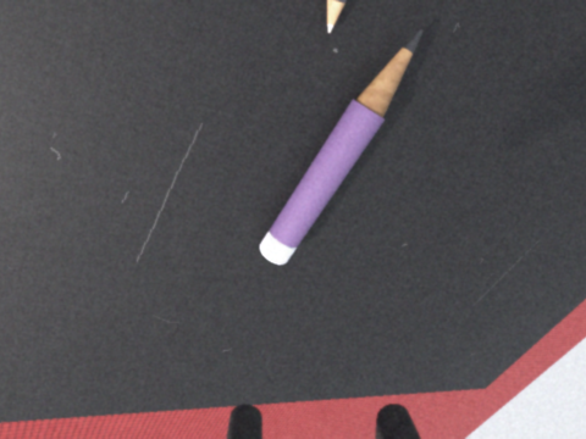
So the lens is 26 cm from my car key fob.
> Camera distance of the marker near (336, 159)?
~15.3 cm.
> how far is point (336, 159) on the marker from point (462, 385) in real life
~37.9 cm.
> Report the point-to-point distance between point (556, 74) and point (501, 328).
~25.4 cm.
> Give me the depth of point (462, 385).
~41.9 cm.
